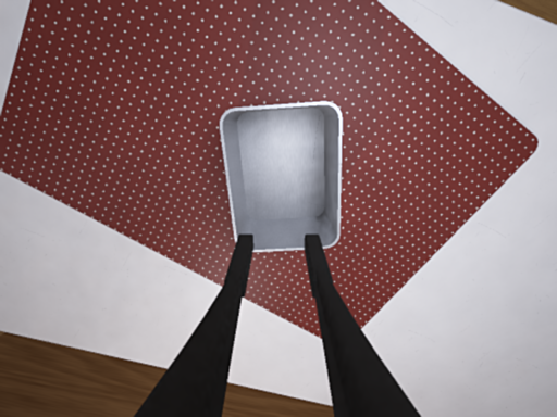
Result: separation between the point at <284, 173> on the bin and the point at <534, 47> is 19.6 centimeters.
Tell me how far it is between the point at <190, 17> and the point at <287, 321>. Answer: 27.1 centimeters
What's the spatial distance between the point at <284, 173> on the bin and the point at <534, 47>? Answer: 19.6 centimeters
